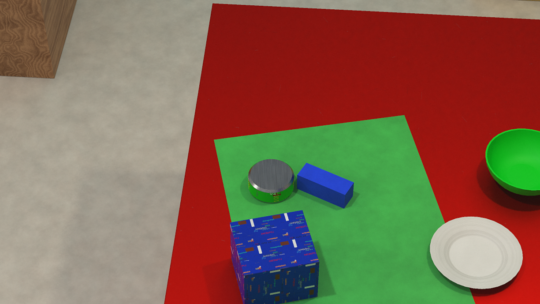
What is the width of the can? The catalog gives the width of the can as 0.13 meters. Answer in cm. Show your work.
Real span ≈ 13.0 cm, as given
No estimate is needed, so the answer is 13.0 cm.
